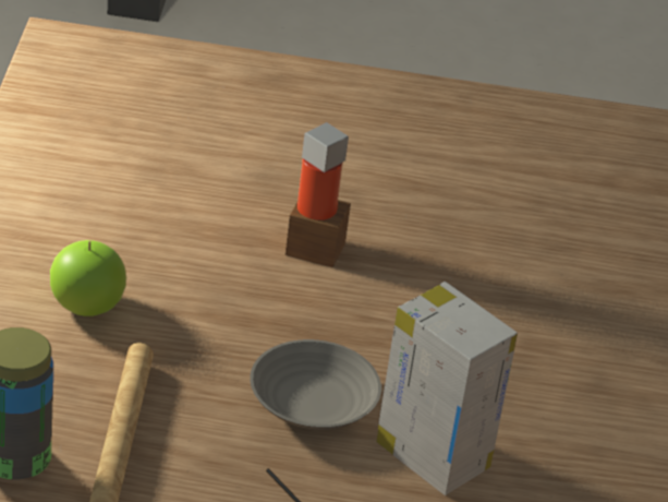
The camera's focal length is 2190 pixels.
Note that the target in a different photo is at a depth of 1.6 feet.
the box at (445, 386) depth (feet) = 6
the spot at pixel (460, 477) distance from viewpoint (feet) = 7
